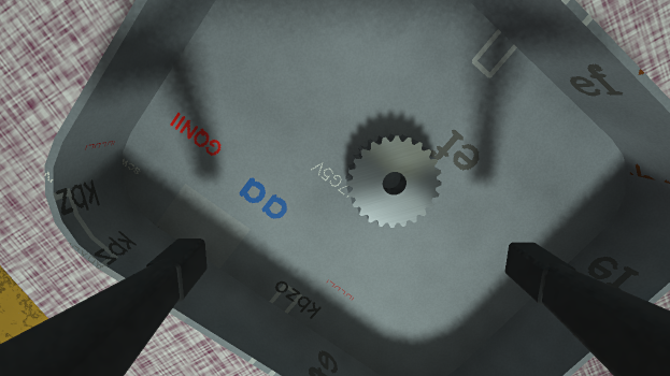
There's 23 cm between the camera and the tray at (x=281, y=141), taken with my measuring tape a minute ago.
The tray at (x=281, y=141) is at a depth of 23 cm.
